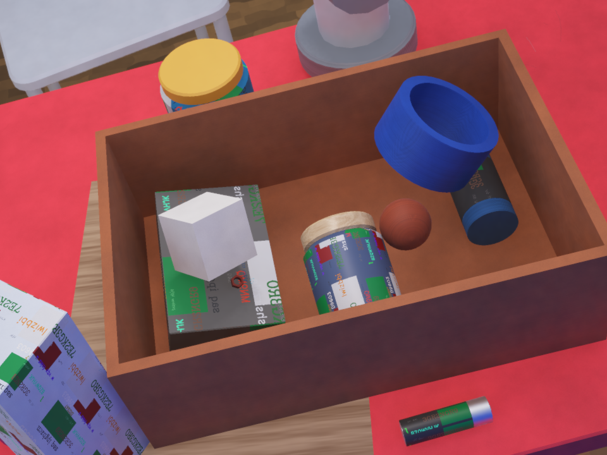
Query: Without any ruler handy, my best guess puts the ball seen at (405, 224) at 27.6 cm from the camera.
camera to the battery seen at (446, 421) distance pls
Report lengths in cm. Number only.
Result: 70.5
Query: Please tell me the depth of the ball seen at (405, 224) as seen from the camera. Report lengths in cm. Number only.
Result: 73.4
